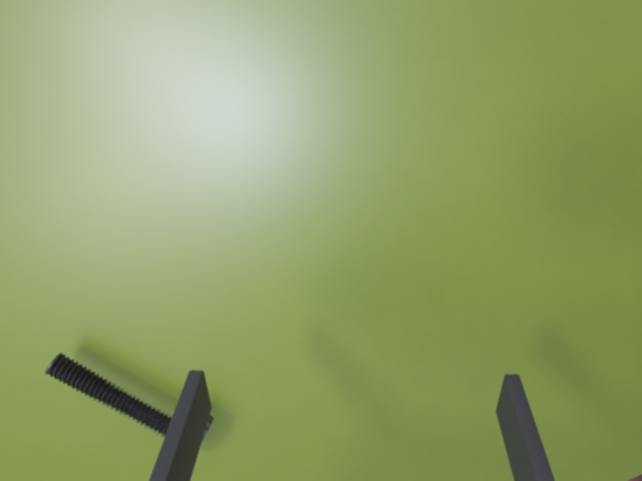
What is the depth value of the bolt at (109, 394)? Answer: 17.3 cm
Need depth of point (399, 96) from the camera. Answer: 15.3 cm
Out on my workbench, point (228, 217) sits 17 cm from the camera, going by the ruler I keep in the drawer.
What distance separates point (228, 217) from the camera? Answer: 17 cm
